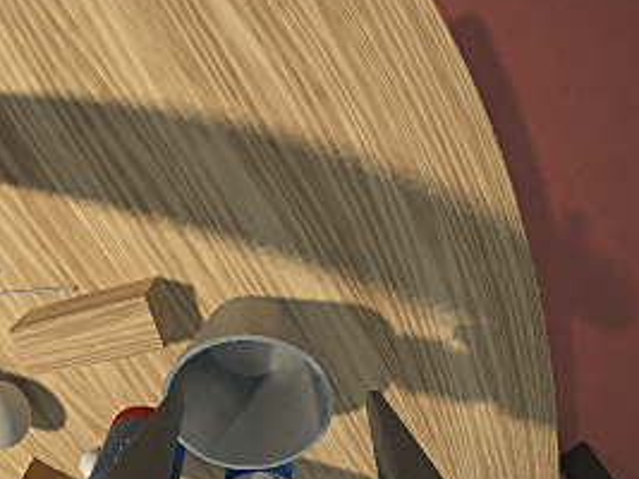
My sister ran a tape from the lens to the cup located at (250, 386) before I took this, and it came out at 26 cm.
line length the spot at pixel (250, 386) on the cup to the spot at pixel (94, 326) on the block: 11 cm
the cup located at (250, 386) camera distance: 26 cm
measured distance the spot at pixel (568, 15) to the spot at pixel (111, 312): 148 cm
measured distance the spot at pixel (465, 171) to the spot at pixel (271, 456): 21 cm
